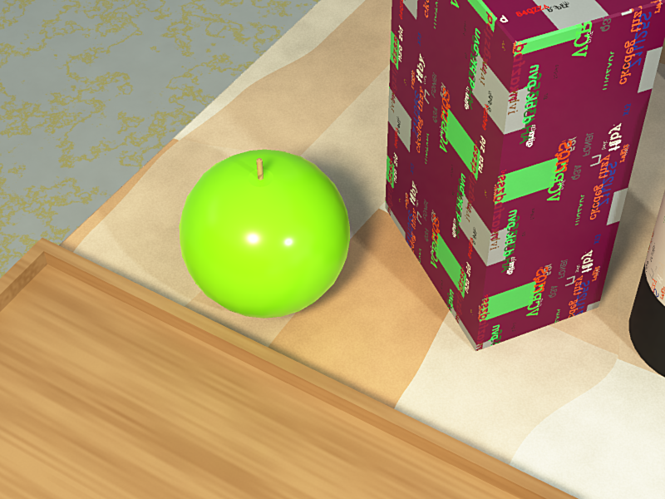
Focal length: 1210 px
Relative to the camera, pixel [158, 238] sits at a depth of 57.5 cm.
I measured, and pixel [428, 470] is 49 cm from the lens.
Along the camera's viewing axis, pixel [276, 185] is 50.6 cm out.
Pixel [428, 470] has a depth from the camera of 49 cm.
